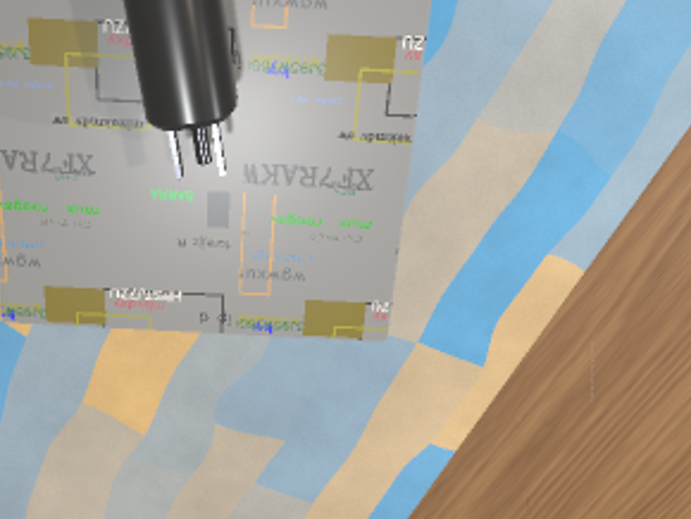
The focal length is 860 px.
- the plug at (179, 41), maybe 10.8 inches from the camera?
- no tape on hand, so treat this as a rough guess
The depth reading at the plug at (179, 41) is 8.8 inches.
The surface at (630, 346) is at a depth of 14.1 inches.
